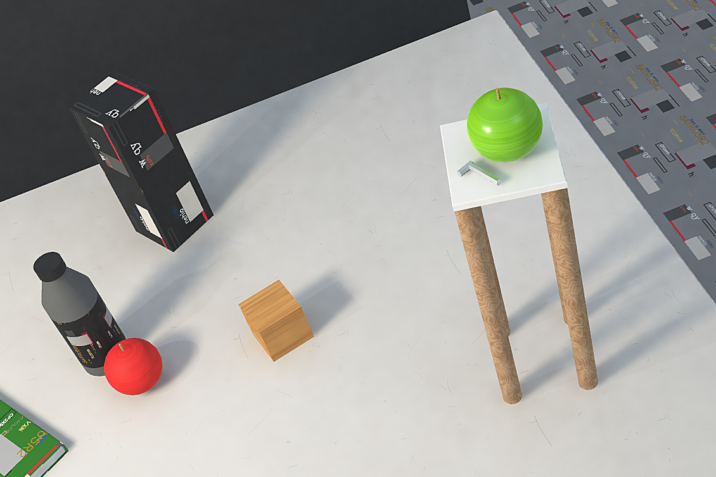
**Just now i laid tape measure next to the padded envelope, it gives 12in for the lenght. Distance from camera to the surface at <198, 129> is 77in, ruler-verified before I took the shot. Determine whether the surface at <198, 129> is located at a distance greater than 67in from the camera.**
Yes.

